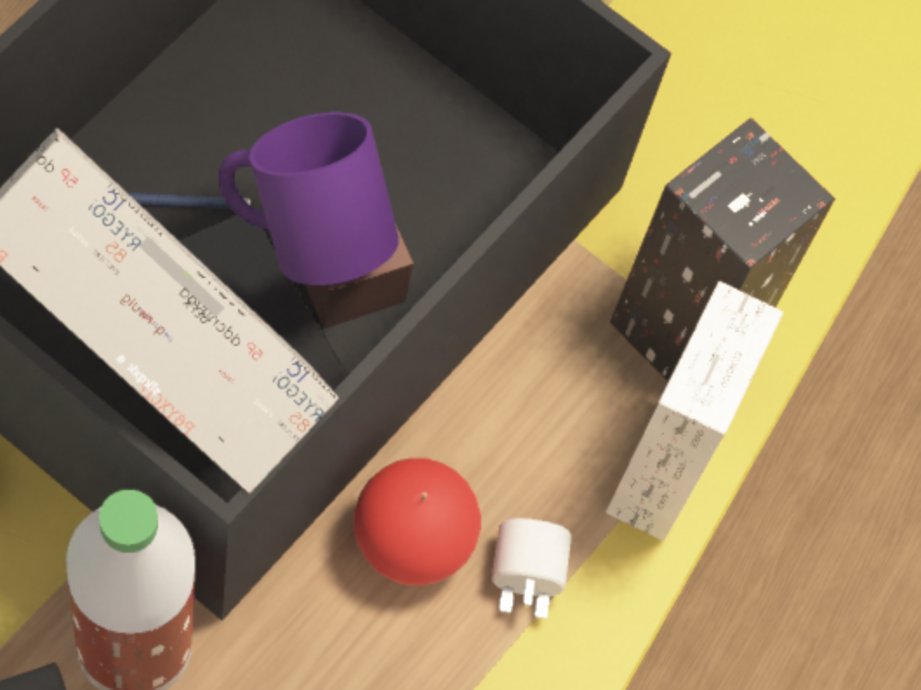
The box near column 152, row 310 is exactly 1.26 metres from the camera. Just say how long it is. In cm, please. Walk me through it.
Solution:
Distance from the camera ≈ 126.0 cm (as stated)
Endpoints: (10, 179), (295, 445)
Apparent span = √((295 − 10)² + (445 − 179)²) = 390 px
Focal length ≈ 2360 px
Actual span = distance from the camera × apparent span ÷ focal length = 126.0 × 390 ÷ 2360 = 20.8 cm
